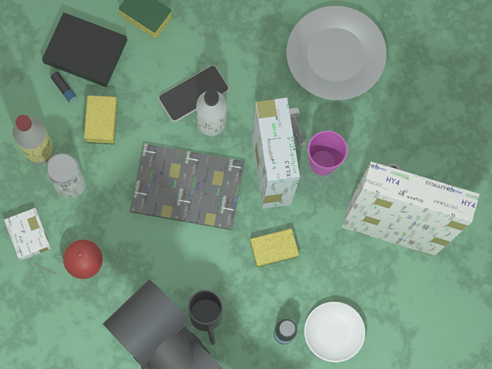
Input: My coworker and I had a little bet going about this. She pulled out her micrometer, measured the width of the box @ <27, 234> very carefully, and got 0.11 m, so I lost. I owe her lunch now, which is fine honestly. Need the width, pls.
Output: 0.11 m
